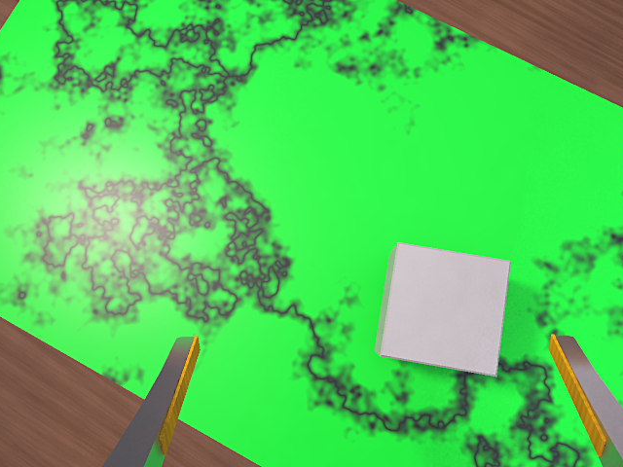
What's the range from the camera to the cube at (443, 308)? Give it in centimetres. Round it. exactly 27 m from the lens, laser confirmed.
Roughly 27 centimetres. The 27 m figure must have the wrong number or unit.
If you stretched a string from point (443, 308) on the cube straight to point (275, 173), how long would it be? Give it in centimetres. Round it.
13 centimetres
